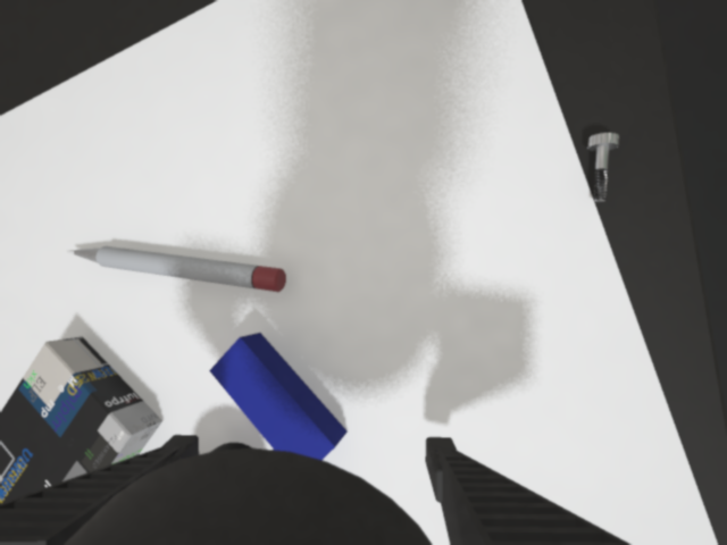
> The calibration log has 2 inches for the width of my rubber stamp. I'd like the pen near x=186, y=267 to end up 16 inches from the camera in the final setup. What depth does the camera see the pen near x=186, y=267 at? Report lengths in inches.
7.1 inches
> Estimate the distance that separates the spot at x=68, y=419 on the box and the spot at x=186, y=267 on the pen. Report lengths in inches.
3.5 inches
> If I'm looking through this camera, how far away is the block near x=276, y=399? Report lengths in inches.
6.3 inches
